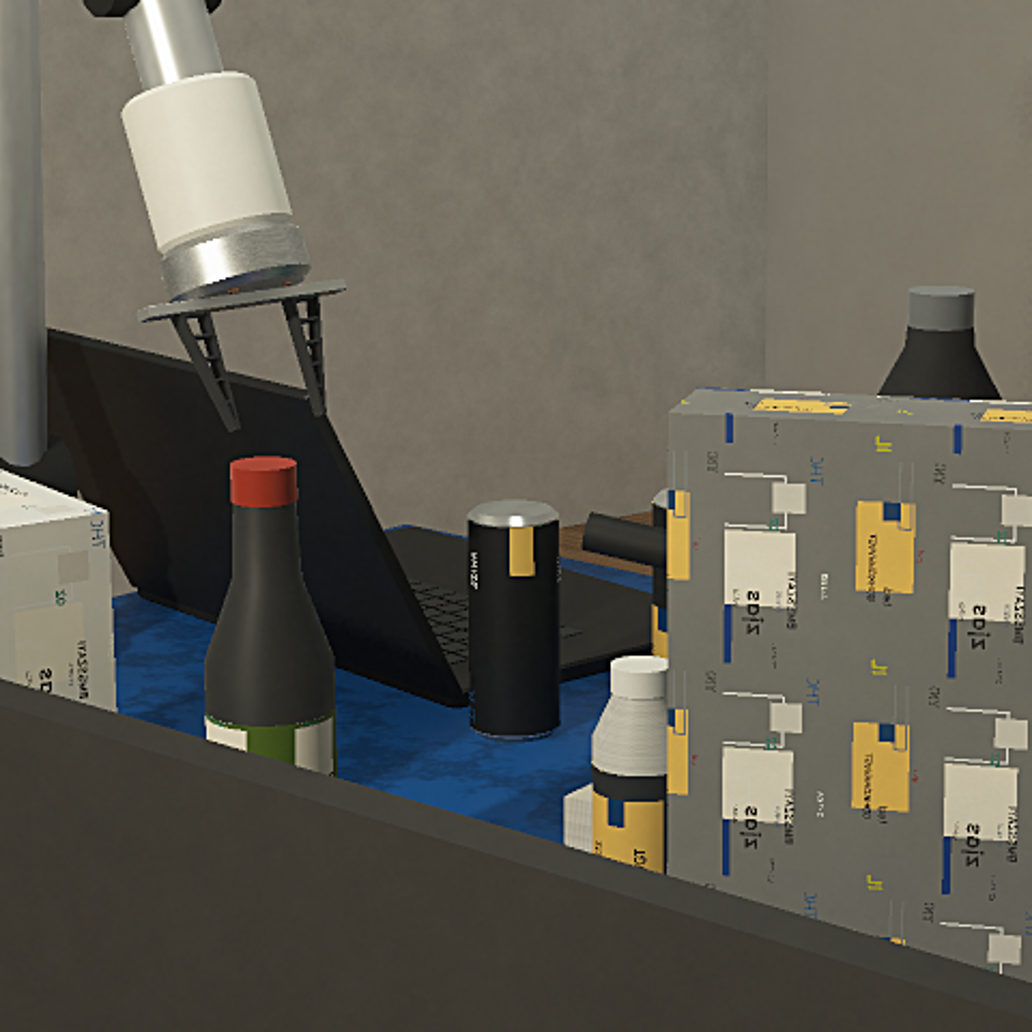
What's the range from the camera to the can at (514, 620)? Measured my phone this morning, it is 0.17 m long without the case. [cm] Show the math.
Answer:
True size ≈ 5.1 cm
Opposite edges: (470, 621), (558, 620)
Size in pixels = √((558 - 470)² + (621 - 620)²) = 88 px
Focal length ≈ 2850 px
Distance = focal length × true size / size in pixels = 2850 × 5.1 / 88 = 165.2 cm
